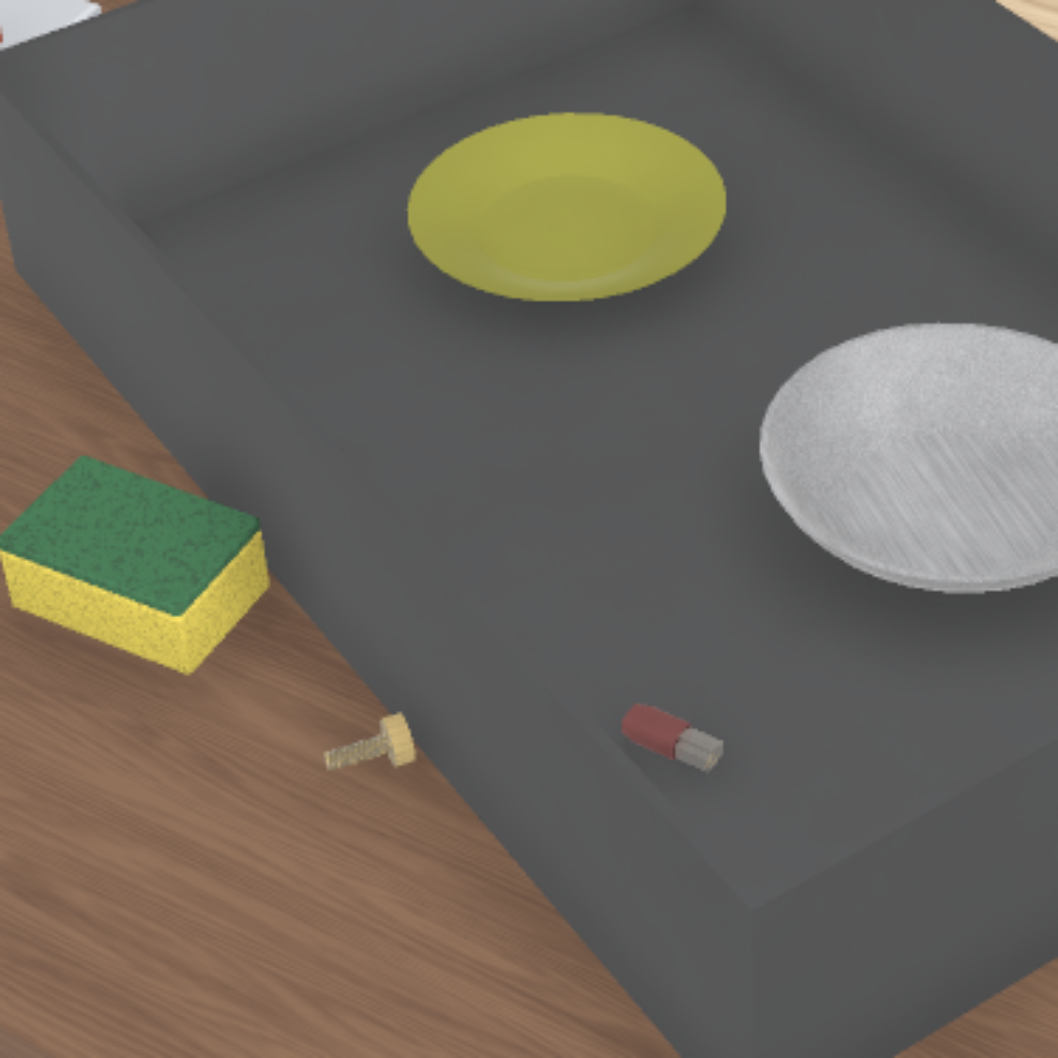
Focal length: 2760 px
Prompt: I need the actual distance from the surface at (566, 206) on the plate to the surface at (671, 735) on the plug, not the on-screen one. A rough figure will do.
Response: Looks like 36 centimetres.

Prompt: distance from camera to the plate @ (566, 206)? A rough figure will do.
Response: 134 centimetres or so.

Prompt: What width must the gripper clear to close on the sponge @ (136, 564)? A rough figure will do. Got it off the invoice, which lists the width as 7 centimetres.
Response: 7 centimetres

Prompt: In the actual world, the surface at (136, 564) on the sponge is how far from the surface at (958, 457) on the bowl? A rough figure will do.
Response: Straight line: 36 centimetres.

